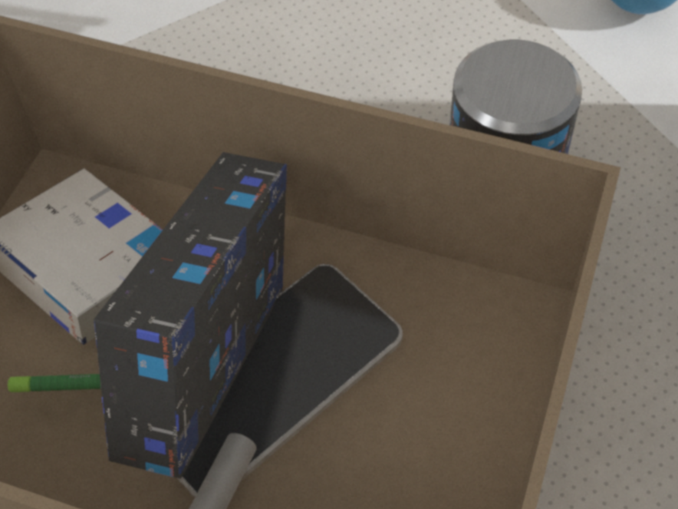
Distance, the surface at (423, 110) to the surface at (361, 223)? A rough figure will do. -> About 5 inches.
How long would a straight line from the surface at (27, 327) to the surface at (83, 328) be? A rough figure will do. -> About 2 inches, straight-line.
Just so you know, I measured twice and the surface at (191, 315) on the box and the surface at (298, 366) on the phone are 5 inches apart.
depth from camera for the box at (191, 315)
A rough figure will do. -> It's 17 inches away.
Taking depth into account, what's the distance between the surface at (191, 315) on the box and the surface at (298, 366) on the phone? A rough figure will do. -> It's 5 inches.
